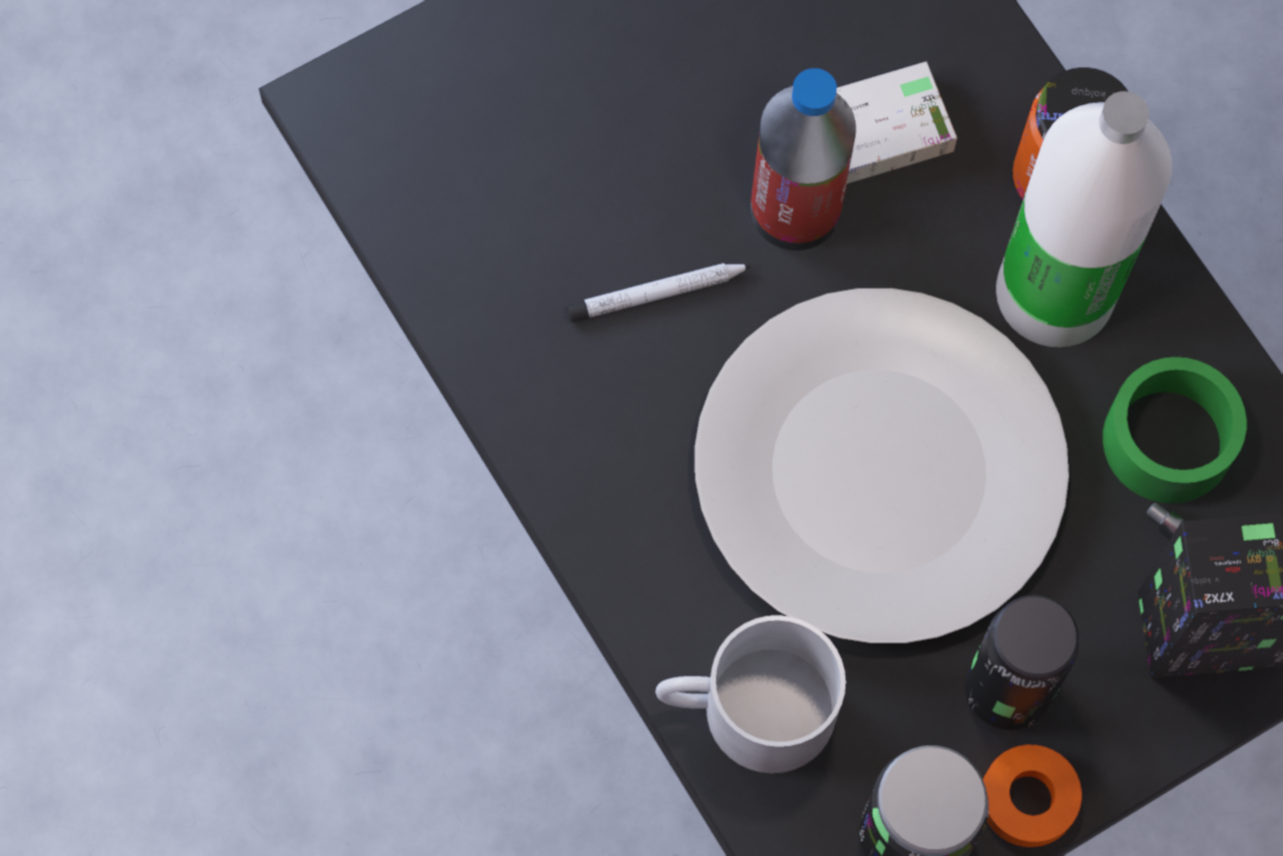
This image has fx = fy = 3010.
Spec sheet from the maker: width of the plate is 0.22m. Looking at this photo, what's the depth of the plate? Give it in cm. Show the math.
Actual size = 22.0 cm, as given
Edges: (696, 465), (1066, 465)
Apparent size = 1066 - 696 = 370 px
Distance = focal length * actual size / apparent size = 3010 * 22.0 / 370 = 179.0 cm
